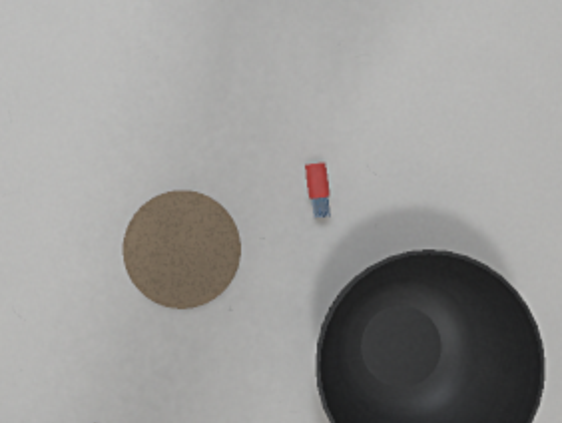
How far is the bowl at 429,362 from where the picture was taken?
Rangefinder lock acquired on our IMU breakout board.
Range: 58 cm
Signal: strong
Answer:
45 cm
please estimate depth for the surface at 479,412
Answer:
42.9 cm
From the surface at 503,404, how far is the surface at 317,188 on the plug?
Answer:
20 cm
